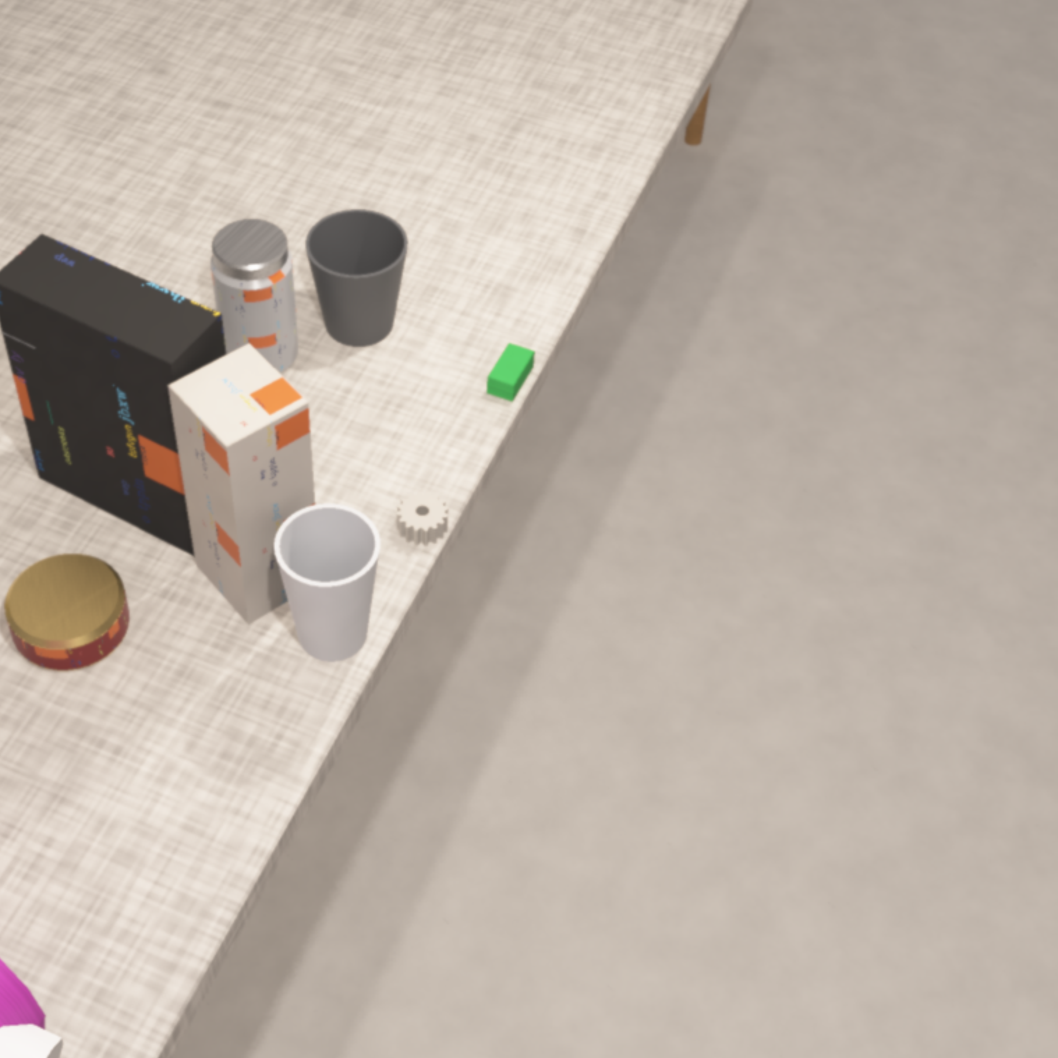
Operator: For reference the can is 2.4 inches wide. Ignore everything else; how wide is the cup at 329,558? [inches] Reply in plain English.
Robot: 1.8 inches
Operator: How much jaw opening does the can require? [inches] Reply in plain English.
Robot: 2.4 inches
